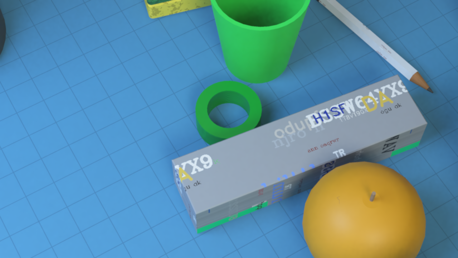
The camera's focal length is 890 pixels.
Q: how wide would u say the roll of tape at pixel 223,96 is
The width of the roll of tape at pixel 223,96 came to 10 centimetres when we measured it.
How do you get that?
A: True size = 10.0 cm (from the question)
Answer: 10.0 cm
